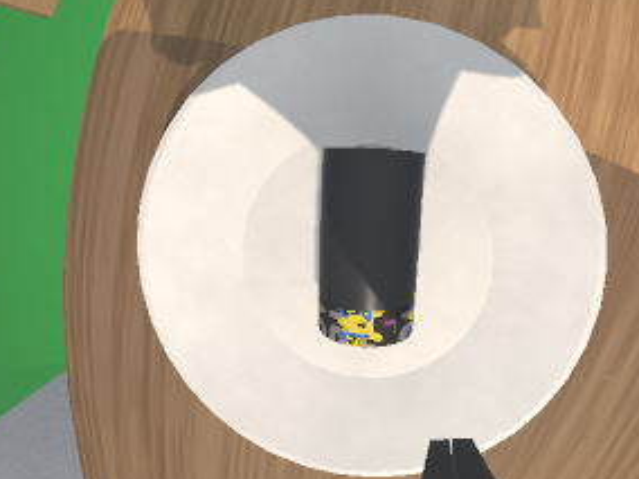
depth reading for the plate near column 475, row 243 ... 145 millimetres.
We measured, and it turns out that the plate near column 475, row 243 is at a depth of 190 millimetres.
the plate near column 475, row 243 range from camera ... 190 millimetres.
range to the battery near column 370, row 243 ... 158 millimetres.
